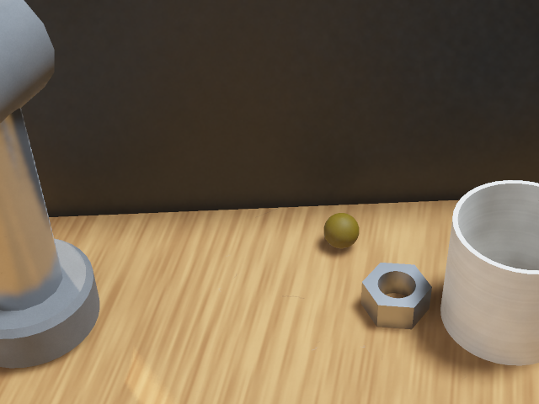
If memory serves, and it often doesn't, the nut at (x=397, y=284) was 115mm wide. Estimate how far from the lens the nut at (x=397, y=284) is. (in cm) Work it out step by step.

Real size ≈ 4.4 cm
Edges: (361, 293), (430, 298)
Apparent size = √((430 - 361)² + (298 - 293)²) = 69 px
Focal length ≈ 890 px
Distance = focal length × real size / apparent size = 890 × 4.4 / 69 = 56.8 cm
